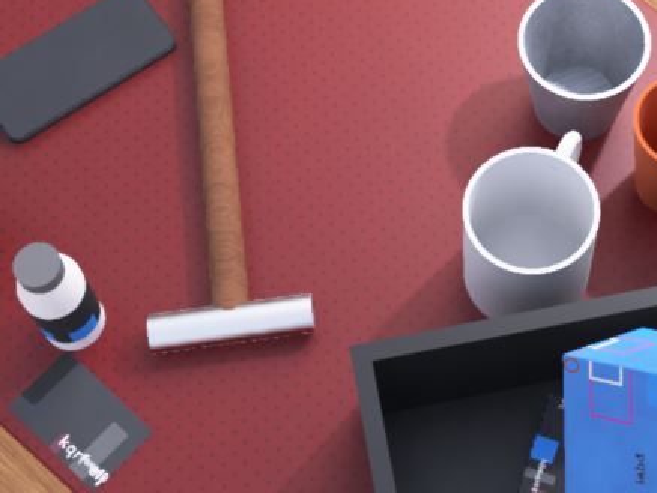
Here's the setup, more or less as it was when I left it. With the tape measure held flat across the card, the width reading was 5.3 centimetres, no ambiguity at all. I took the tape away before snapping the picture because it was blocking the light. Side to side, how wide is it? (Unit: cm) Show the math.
Actual size ≈ 5.3 cm (your figure)
No estimate is needed, so the answer is 5.3 cm.
